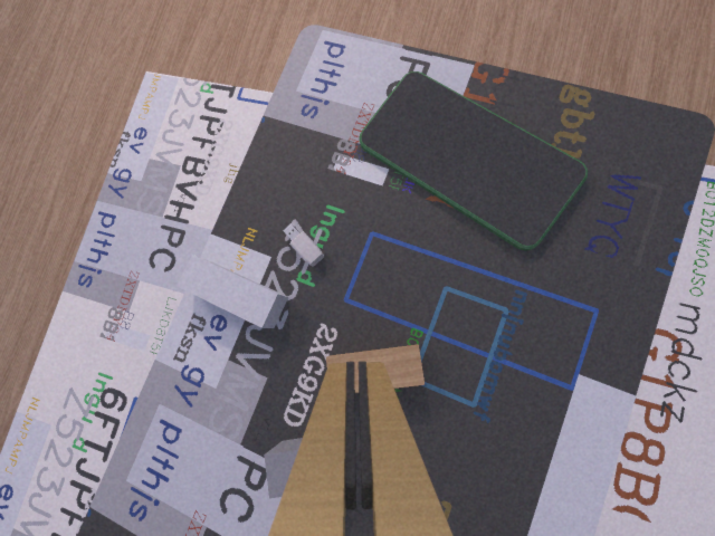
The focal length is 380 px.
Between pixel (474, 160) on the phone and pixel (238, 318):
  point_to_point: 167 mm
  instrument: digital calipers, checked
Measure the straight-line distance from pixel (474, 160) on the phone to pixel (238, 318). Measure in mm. According to the information above, 167 mm.
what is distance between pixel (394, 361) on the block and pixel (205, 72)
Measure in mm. Straight line: 1205 mm.
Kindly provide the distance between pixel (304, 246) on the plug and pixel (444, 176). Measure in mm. 90 mm
